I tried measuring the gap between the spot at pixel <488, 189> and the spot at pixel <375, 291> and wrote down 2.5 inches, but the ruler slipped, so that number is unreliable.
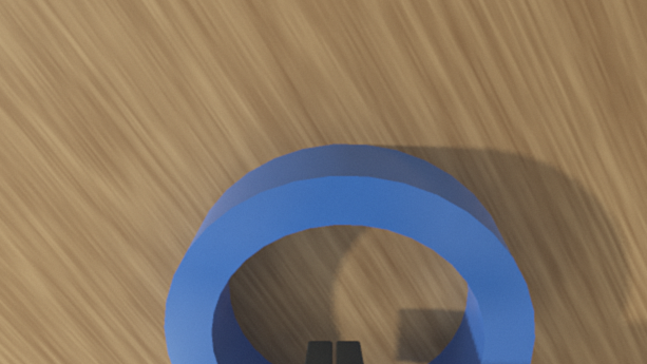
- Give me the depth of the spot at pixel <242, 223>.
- 5.5 inches.
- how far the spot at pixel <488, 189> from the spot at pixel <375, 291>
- 1.9 inches.
